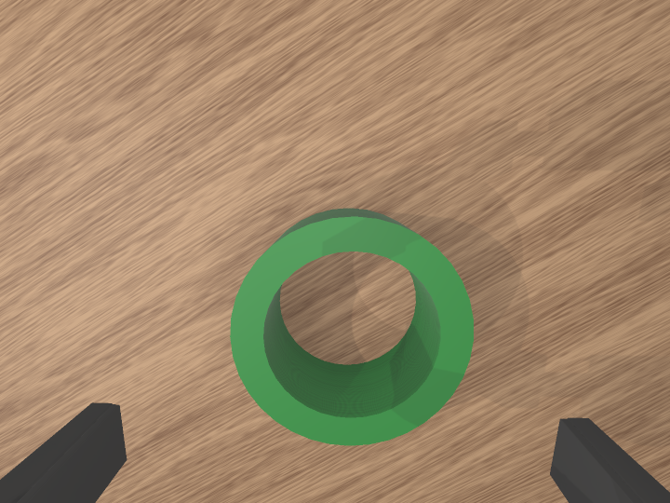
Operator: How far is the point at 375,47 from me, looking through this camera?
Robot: 17.8 cm.
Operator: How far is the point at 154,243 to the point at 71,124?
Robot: 7.2 cm.
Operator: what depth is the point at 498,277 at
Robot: 20 cm.
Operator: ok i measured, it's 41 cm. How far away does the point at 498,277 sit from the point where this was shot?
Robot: 41 cm.
